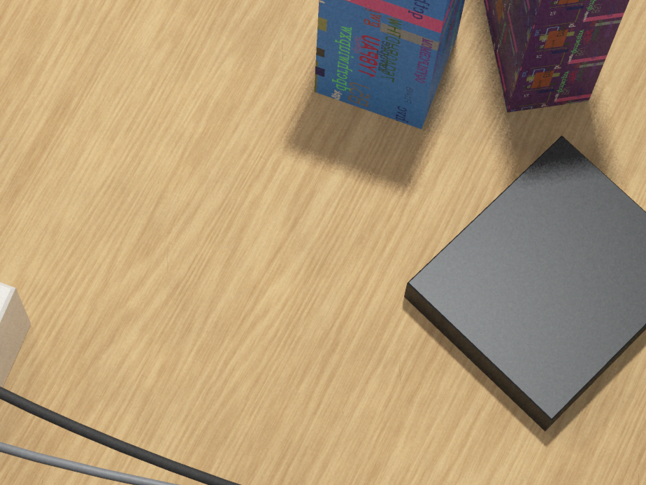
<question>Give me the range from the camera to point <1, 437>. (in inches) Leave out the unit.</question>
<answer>43.2</answer>
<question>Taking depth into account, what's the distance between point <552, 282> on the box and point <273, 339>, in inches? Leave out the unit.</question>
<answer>6.9</answer>
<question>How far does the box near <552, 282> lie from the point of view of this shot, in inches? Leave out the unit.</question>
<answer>43.7</answer>
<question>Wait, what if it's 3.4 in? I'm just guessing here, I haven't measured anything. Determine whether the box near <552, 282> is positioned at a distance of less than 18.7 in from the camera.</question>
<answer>no</answer>
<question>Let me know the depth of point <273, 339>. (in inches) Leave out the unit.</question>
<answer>44.2</answer>
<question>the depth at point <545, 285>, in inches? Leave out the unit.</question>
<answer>43.6</answer>
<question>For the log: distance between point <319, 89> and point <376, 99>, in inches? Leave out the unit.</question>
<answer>1.6</answer>
